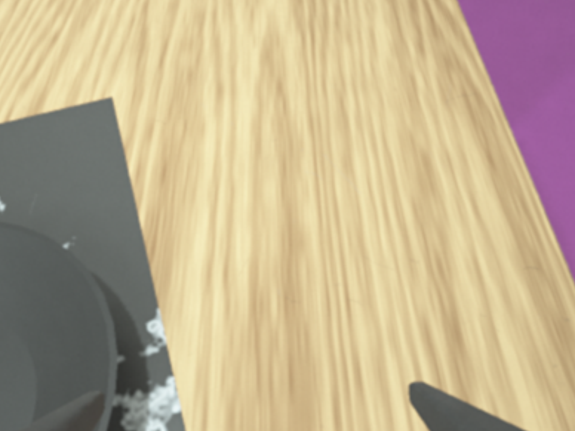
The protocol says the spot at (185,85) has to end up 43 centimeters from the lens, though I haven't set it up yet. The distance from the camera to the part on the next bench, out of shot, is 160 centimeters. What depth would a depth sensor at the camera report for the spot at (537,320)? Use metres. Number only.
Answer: 0.264
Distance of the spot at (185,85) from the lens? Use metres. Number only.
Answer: 0.377
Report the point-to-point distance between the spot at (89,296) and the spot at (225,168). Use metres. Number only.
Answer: 0.114
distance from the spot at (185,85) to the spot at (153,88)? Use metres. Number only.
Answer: 0.022
